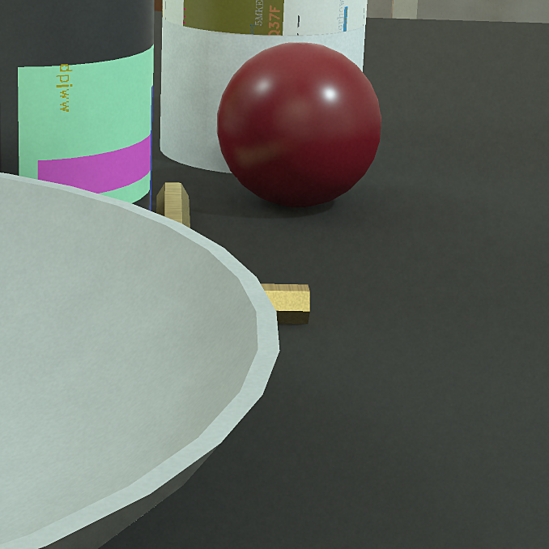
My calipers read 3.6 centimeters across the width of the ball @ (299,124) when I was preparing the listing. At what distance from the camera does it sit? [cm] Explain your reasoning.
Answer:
True span = 3.6 cm (from the question)
Opposite edges: (217, 124), (380, 124)
Span in pixels = 380 - 217 = 163 px
Focal length ~ 1450 px
Distance = focal length * true span / span in pixels = 1450 * 3.6 / 163 = 32.0 cm
